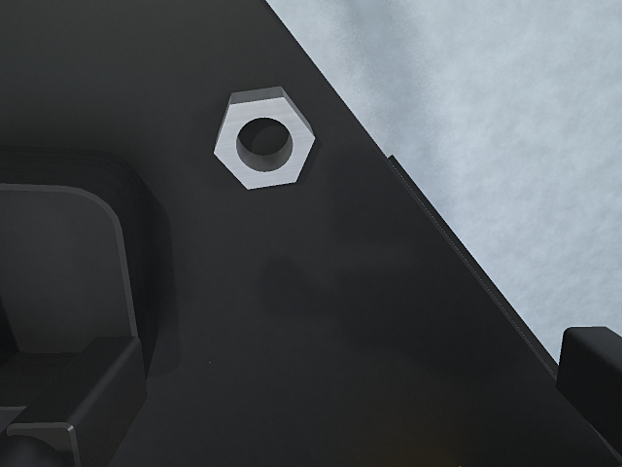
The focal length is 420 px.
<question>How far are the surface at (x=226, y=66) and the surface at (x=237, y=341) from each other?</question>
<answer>About 6.5 inches.</answer>
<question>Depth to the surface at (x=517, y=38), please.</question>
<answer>About 40.3 inches.</answer>
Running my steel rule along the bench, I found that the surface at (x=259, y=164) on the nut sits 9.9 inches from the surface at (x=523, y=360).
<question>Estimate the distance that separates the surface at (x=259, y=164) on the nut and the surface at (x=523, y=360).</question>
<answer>9.9 inches.</answer>
